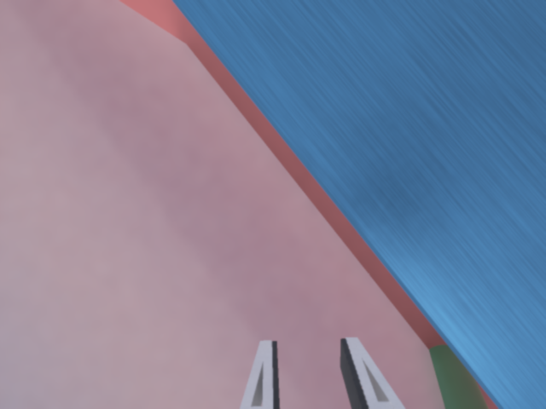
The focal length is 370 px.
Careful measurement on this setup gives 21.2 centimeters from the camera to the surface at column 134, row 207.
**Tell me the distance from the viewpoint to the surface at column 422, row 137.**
10.3 centimeters.

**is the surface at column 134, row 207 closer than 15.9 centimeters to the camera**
No.

